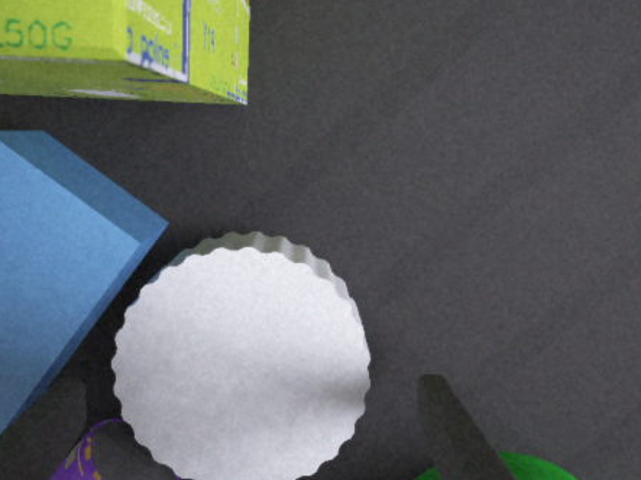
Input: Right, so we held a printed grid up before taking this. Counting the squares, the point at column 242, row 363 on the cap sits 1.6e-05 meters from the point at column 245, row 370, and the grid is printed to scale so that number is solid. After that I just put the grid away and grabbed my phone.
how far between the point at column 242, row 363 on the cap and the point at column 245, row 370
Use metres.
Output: It looks closer to 0.002 meters, so I'd double-check that 1.6e-05 meters.
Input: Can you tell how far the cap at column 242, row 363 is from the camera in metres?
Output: 0.122 meters
